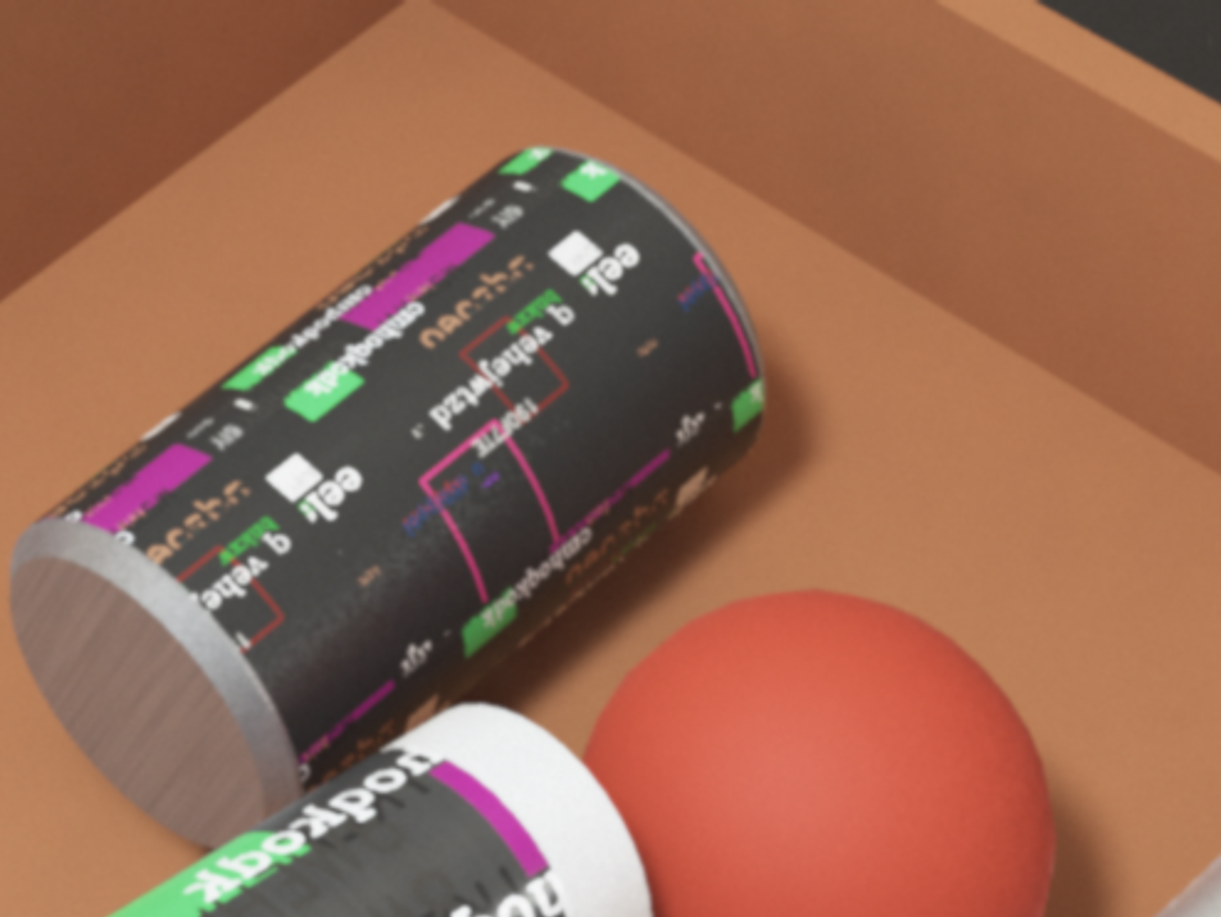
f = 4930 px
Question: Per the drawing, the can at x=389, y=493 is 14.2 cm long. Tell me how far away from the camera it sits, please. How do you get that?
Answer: Actual size ≈ 14.2 cm (from the question)
Opposite edges: (75, 743), (712, 249)
Apparent size = √((712 − 75)² + (743 − 249)²) = 806 px
Distance = focal length × actual size / apparent size = 4930 × 14.2 / 806 = 86.9 cm
